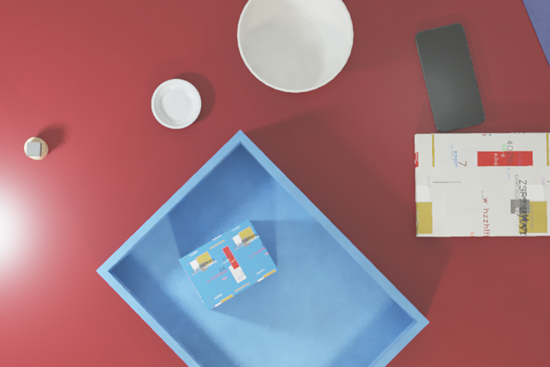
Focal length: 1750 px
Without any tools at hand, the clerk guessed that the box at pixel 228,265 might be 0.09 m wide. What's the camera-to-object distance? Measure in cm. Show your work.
True size ≈ 12.0 cm
Endpoints: (193, 285), (263, 244)
Apparent size = √((263 − 193)² + (285 − 244)²) = 81 px
Distance from the camera = focal length × true size ÷ apparent size = 1750 × 12.0 ÷ 81 = 259.3 cm
